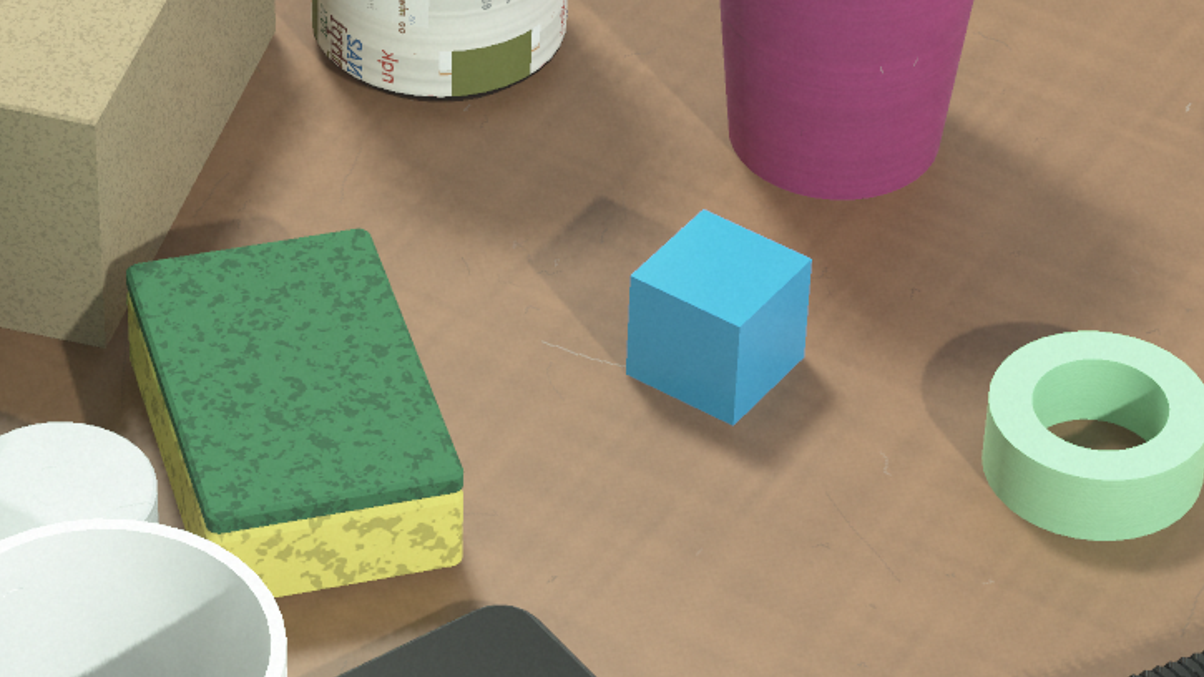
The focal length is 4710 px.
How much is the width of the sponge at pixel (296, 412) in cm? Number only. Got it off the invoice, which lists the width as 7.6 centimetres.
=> 7.6
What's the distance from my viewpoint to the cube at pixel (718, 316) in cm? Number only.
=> 128.3
